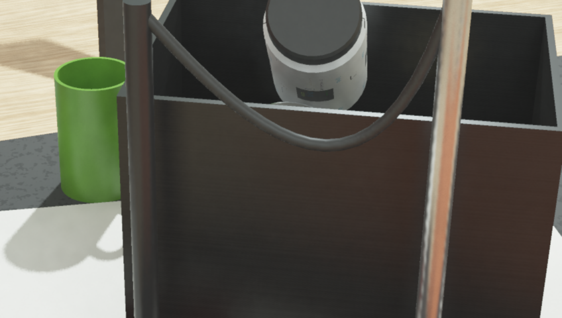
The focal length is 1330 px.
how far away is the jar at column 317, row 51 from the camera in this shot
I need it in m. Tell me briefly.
0.93 meters, roughly.
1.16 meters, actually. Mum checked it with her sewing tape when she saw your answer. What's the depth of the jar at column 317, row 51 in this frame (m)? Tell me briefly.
1.16 meters from the camera.
